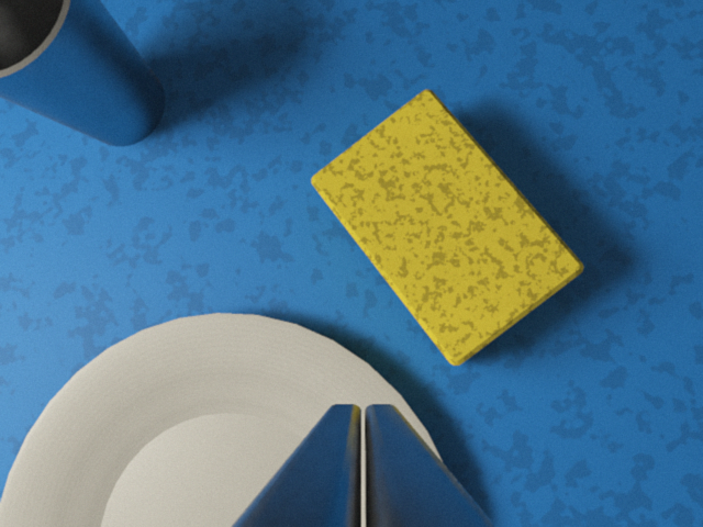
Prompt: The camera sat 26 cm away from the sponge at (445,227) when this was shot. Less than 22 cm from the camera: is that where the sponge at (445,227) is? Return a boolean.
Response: false

